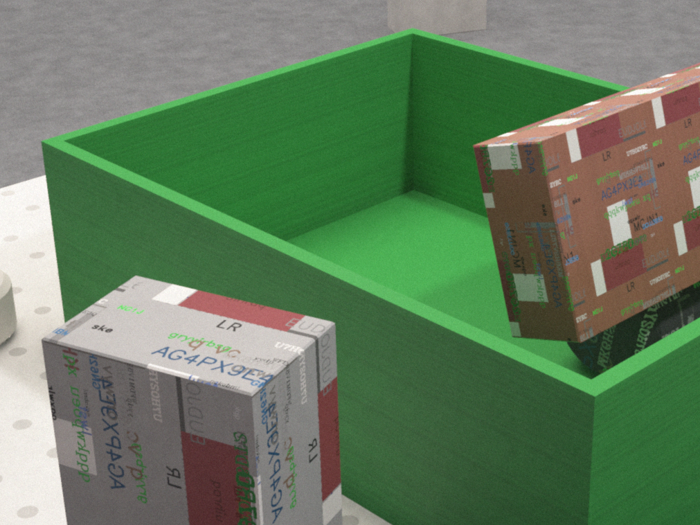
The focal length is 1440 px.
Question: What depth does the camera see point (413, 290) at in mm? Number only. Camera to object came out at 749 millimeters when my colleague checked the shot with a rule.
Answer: 749

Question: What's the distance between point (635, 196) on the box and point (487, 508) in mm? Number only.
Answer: 142

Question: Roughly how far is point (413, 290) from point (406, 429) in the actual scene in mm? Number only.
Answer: 211

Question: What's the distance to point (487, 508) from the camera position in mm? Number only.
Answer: 522

